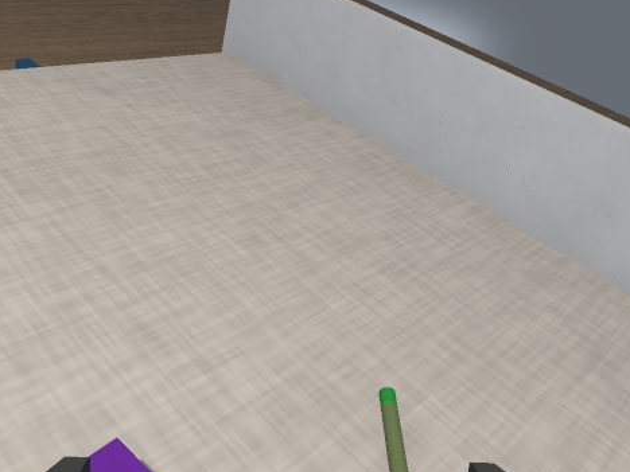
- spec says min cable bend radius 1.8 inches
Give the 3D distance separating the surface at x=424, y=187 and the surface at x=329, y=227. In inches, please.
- ~6.4 inches
